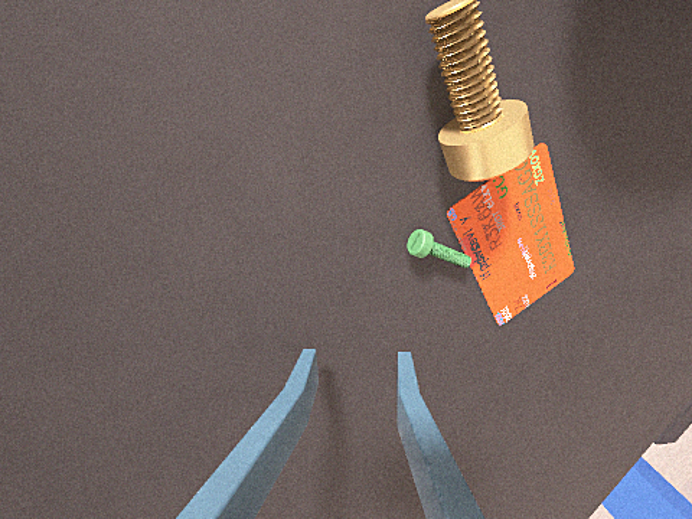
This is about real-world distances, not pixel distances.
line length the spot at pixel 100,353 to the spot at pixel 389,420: 0.145 metres
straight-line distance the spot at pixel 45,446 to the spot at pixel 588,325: 0.286 metres
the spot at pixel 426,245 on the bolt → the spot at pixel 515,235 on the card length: 0.057 metres
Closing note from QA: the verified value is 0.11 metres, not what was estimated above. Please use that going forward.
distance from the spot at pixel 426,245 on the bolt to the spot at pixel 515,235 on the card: 0.11 metres
